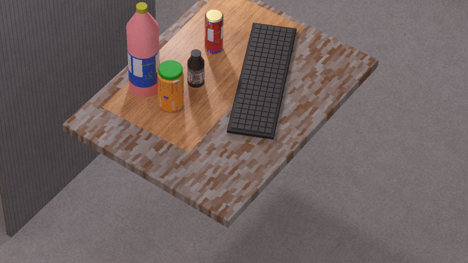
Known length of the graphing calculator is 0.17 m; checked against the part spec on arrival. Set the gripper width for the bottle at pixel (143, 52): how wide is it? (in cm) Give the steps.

Distance from the camera ≈ 386.3 cm
Edge pixels: (127, 50), (159, 49)
Apparent size = √((159 − 127)² + (50 − 49)²) = 32 px
Focal length ≈ 1420 px
Physical size = distance from the camera × apparent size ÷ focal length = 386.3 × 32 ÷ 1420 = 8.7 cm
